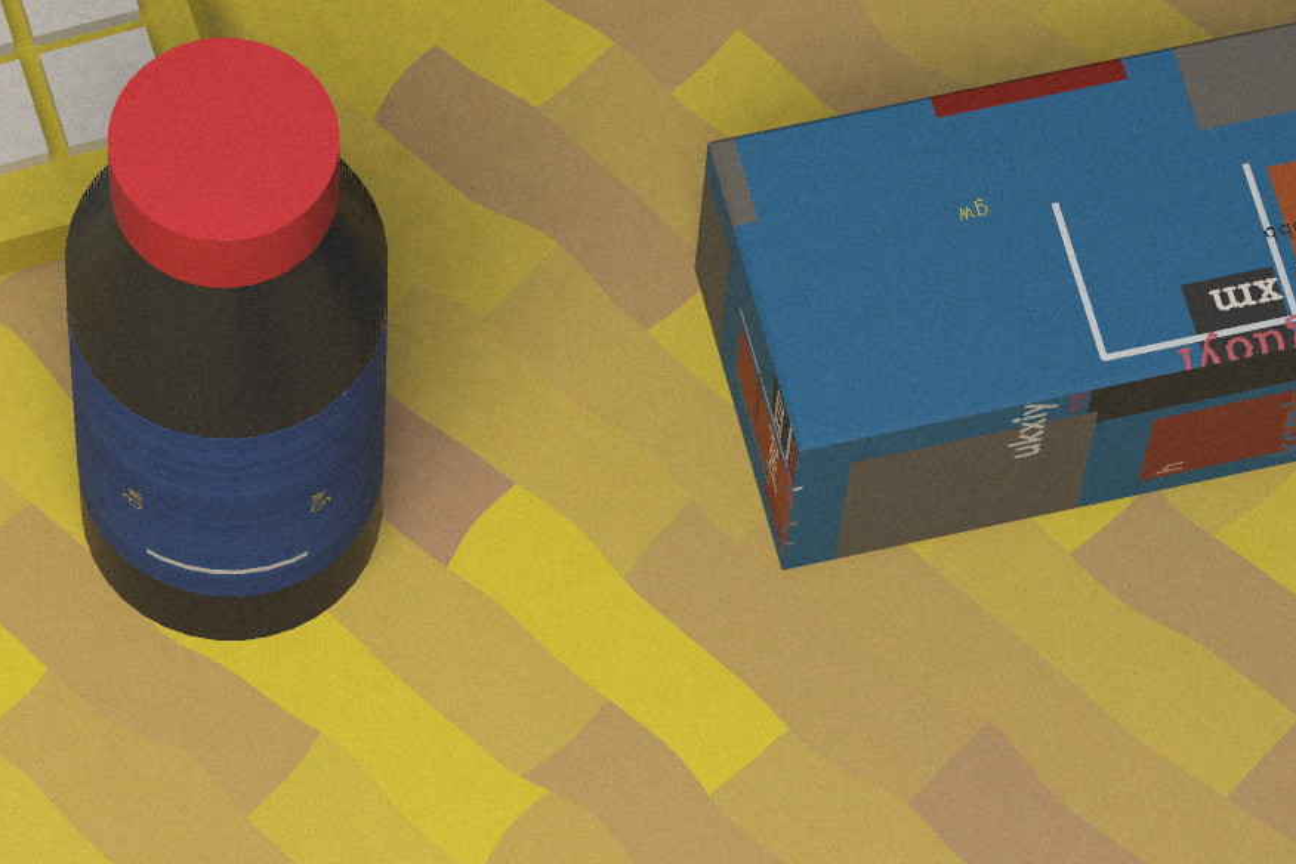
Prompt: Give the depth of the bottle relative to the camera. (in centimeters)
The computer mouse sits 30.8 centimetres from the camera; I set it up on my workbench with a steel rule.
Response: 90.9cm.

